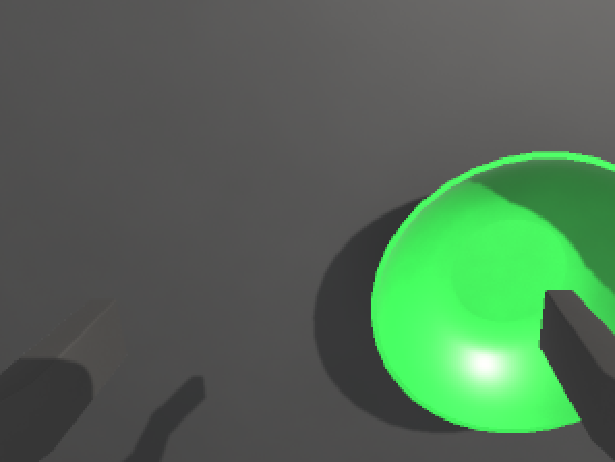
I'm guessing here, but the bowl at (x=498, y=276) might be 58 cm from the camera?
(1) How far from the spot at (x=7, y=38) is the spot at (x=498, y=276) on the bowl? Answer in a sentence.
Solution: In the real scene, the spot at (x=498, y=276) on the bowl and the spot at (x=7, y=38) are separated by 28.9 cm, point to point.
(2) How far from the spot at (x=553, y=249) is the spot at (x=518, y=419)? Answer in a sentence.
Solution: In the real scene, the spot at (x=518, y=419) and the spot at (x=553, y=249) are separated by 10.1 cm, point to point.
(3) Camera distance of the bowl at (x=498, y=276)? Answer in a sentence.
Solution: The range from the camera to the bowl at (x=498, y=276) is 29.8 cm.
